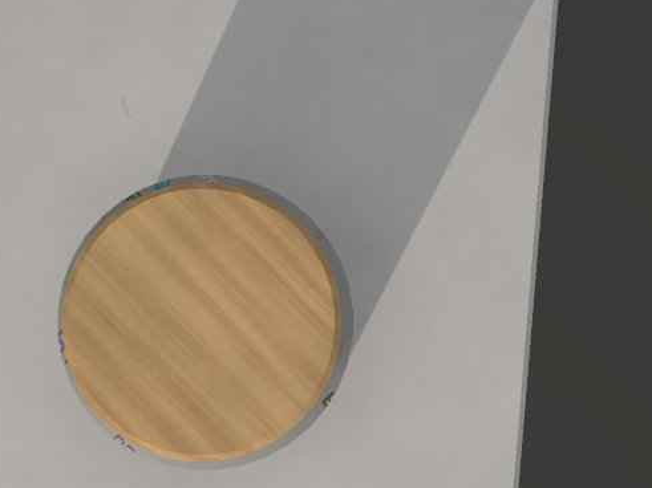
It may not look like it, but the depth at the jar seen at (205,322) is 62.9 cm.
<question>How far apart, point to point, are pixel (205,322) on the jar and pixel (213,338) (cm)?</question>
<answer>0.5 cm</answer>
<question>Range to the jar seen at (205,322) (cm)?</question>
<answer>62.9 cm</answer>
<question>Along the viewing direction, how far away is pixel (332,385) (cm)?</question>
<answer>64.6 cm</answer>
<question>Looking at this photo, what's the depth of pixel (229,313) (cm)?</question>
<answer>62.9 cm</answer>
